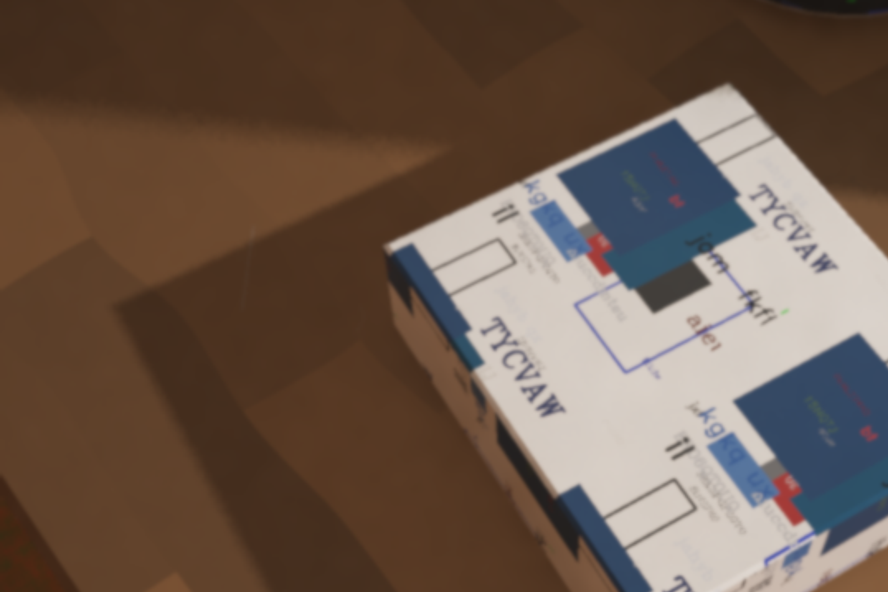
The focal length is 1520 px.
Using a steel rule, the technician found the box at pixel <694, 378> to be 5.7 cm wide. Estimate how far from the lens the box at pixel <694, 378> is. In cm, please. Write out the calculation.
Physical size ≈ 5.7 cm (as stated)
Edges: (501, 487), (872, 242)
Apparent size = √((872 - 501)² + (487 - 242)²) = 445 px
Depth = focal length × physical size / apparent size = 1520 × 5.7 / 445 = 19.5 cm
